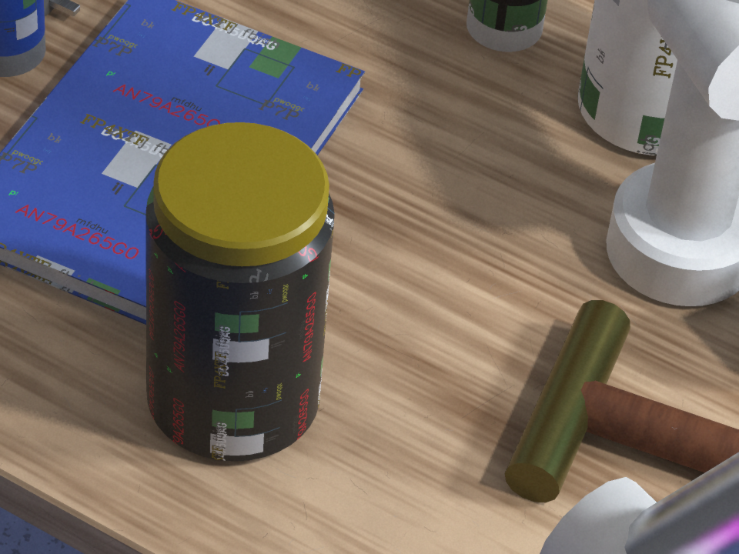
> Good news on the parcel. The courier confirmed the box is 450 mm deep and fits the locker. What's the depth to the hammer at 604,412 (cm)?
114.8 cm
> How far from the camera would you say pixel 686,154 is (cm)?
116.9 cm
